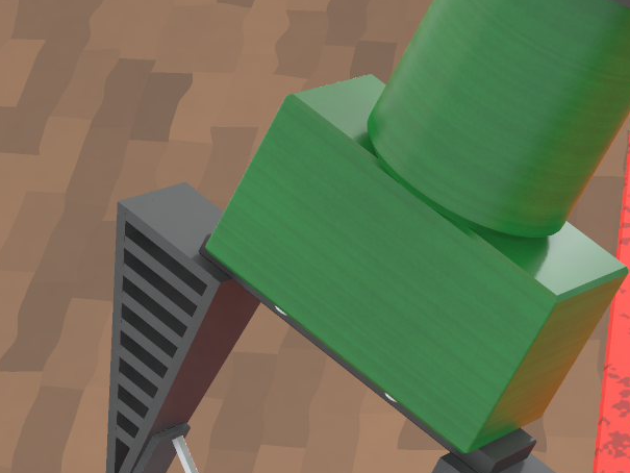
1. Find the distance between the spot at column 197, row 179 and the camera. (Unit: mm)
about 3161 mm
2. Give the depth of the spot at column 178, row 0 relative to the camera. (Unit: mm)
about 3460 mm
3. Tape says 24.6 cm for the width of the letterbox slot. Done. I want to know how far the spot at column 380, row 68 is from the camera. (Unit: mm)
about 3325 mm
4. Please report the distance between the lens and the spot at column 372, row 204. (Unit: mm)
about 730 mm
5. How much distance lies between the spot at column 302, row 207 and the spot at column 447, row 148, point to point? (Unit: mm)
about 45 mm
